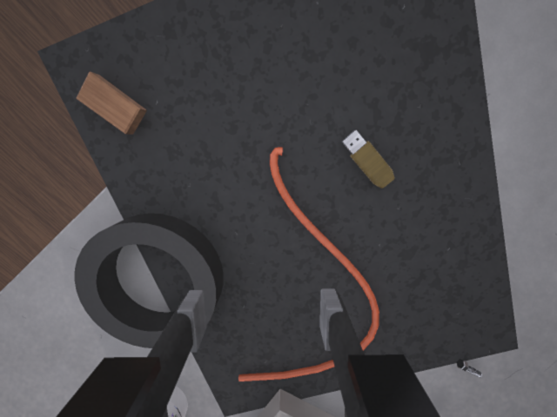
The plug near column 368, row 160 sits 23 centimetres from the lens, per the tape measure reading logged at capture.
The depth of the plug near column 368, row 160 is 23 centimetres.
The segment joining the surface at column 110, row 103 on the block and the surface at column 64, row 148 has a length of 127.1 centimetres.
